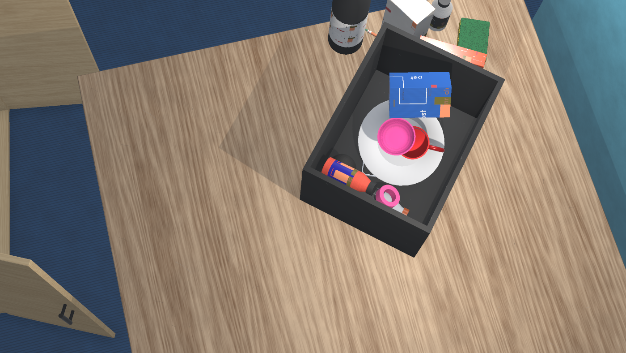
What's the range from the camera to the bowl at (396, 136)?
2 meters.
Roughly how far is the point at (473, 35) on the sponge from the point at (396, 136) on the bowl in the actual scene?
0.4 meters.
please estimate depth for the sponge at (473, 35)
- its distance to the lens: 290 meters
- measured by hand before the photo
It looks closer to 2.2 meters, so I'd double-check that 290 meters.
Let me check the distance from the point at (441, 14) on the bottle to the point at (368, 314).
0.8 meters.
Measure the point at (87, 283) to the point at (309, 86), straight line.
1 meter.
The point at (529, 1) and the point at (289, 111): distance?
1.3 meters.
